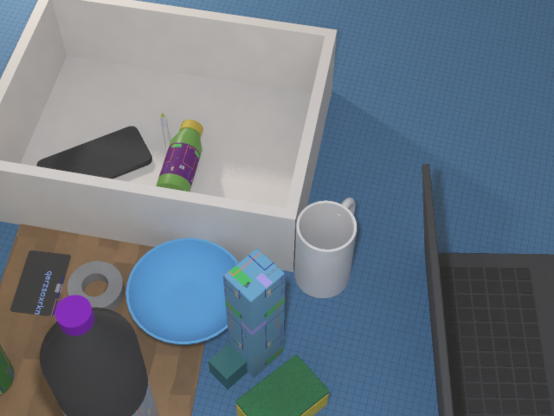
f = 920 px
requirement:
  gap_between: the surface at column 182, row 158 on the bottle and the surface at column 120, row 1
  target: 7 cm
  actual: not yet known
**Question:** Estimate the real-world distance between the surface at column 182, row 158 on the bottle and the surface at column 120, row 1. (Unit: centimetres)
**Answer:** 23.5

